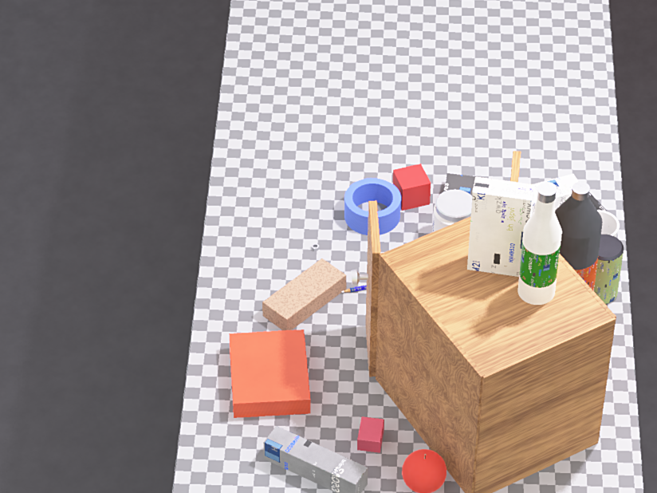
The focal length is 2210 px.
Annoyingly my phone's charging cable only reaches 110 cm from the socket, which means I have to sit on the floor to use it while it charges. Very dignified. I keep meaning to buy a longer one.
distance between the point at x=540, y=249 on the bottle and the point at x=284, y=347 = 59 cm
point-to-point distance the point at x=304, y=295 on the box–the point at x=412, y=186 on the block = 33 cm
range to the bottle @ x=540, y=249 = 347 cm
